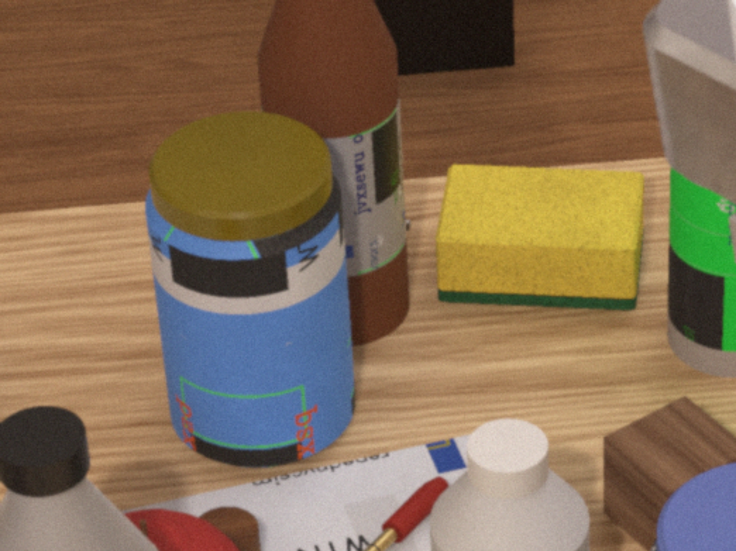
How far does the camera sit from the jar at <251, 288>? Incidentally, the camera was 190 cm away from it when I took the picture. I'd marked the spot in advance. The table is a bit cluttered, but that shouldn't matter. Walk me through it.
Depth = 190.0 cm (from the question)
No estimate is needed, so the answer is 190.0 cm.
